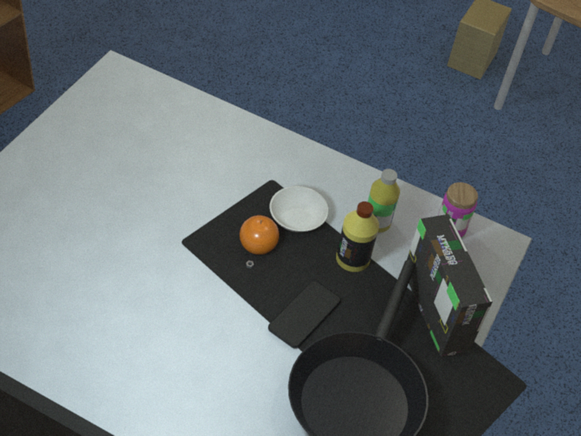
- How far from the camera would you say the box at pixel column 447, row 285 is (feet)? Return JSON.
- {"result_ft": 5.2}
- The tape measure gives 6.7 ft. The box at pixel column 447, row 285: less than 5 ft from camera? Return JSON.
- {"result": false}
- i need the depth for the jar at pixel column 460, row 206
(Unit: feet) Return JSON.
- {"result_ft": 7.4}
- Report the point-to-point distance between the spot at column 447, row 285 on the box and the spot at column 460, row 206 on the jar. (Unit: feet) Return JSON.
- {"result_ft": 1}
